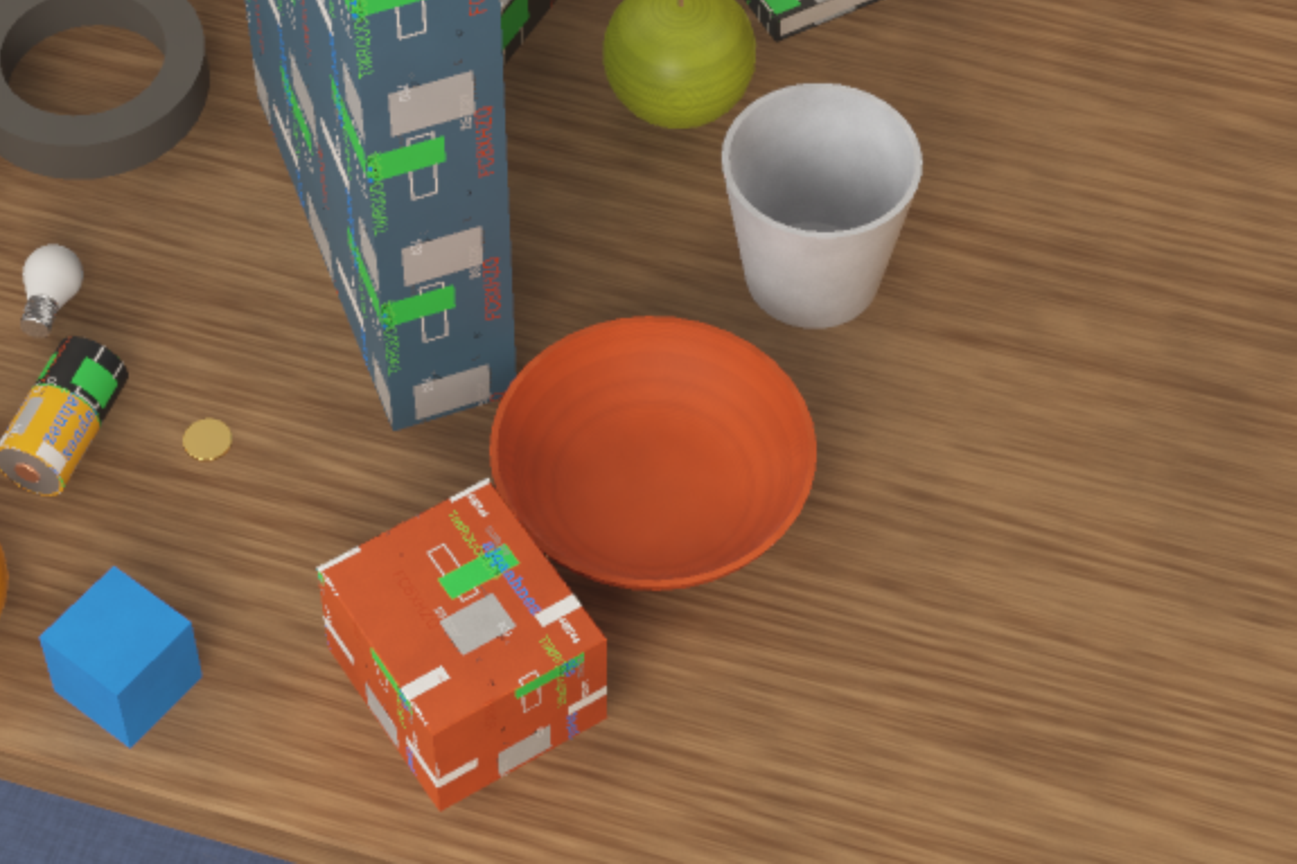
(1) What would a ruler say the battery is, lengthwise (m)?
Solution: 0.07 metres
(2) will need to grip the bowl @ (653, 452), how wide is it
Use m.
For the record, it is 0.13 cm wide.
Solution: I think there's been a mix-up: it looks like 0.13 metres, not 0.13 cm.
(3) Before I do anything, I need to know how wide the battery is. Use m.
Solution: 0.03 metres
